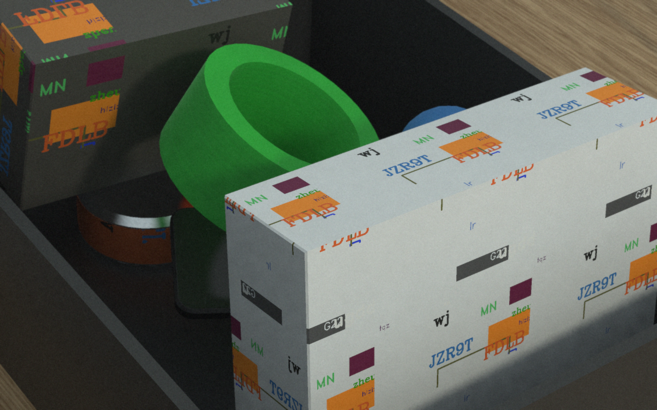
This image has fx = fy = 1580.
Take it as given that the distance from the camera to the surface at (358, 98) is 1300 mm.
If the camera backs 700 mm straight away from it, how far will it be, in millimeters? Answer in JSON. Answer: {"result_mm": 2000}
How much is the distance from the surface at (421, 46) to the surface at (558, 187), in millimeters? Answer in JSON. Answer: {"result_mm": 322}
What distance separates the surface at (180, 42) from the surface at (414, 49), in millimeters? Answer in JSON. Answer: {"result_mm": 225}
